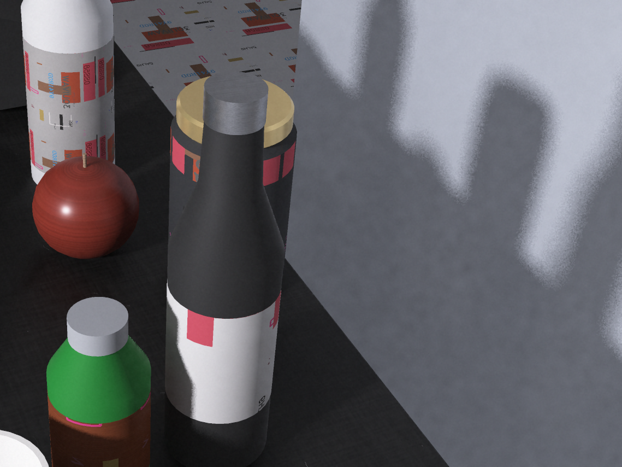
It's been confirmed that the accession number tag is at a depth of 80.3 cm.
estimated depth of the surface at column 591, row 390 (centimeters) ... 102.9
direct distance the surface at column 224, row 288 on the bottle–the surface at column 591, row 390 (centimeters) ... 57
